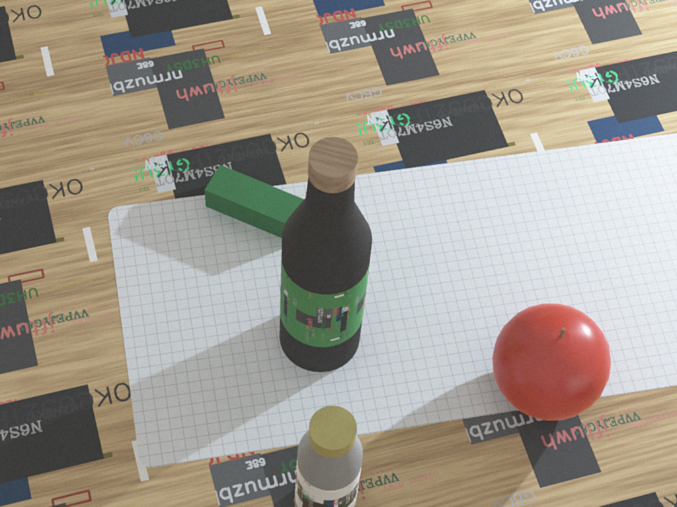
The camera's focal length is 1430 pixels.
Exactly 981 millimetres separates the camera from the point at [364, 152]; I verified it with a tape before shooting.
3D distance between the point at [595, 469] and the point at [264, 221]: 264 millimetres
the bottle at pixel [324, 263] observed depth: 785 millimetres
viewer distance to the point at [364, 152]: 981 millimetres
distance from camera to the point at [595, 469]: 866 millimetres
